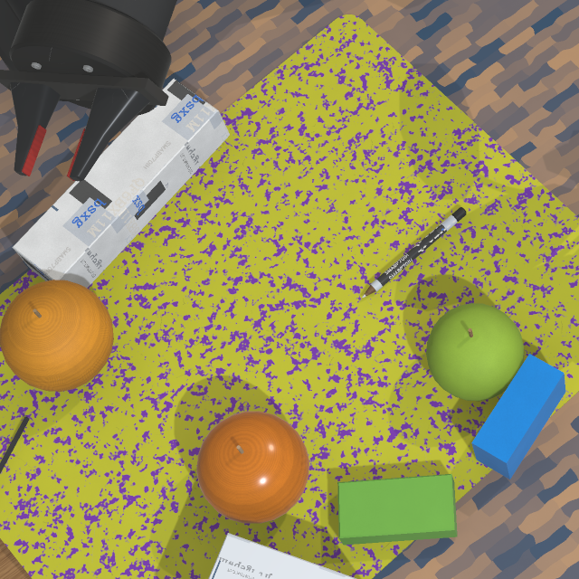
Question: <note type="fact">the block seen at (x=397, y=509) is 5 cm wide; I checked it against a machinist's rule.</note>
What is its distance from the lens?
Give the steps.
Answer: True size = 5.0 cm (your figure)
Opposite edges: (394, 477), (399, 540)
Apparent size = sqrt((399 - 394)**2 + (540 - 477)**2) = 63 px
Focal length ~ 1570 px
Depth = focal length * true size / apparent size = 1570 * 5.0 / 63 = 124.6 cm
